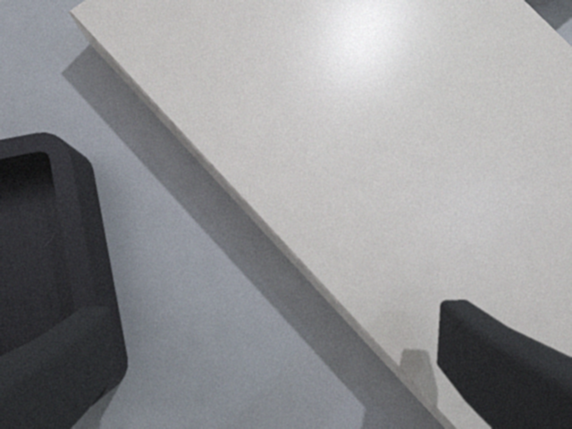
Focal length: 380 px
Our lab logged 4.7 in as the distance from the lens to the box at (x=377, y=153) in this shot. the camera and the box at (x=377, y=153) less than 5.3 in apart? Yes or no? Yes
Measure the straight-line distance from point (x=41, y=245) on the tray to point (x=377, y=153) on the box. 4.3 in
